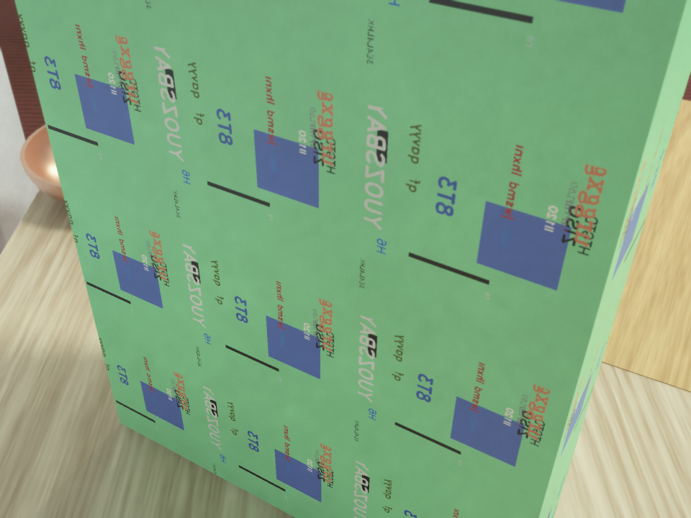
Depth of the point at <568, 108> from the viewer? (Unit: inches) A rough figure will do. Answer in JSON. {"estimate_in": 7}
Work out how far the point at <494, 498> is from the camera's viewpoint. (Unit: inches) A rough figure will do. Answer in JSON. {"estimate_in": 10}
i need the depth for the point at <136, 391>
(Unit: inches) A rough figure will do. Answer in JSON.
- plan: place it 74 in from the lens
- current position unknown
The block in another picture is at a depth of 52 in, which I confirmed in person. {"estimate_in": 14}
